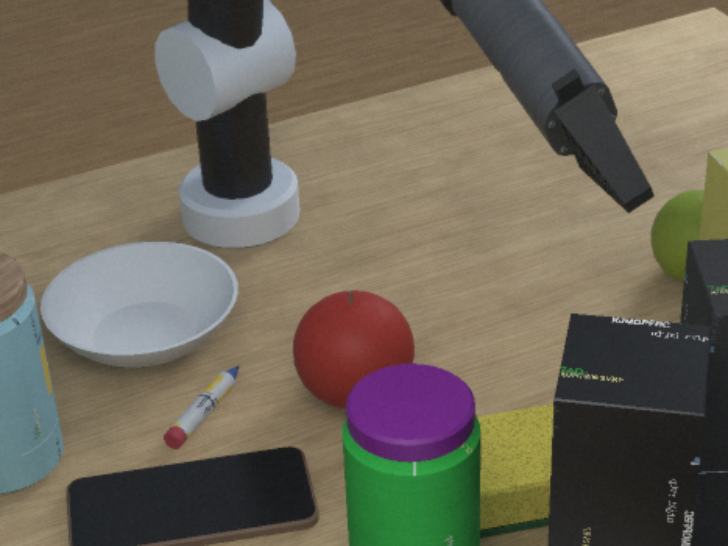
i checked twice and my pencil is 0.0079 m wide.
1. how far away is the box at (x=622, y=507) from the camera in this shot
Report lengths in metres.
0.76
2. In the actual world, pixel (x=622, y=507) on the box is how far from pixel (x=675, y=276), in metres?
0.41
